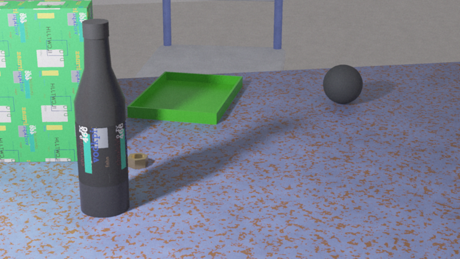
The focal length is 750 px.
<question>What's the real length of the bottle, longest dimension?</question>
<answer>9.3 inches.</answer>
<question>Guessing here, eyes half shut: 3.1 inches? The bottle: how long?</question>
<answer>9.3 inches.</answer>
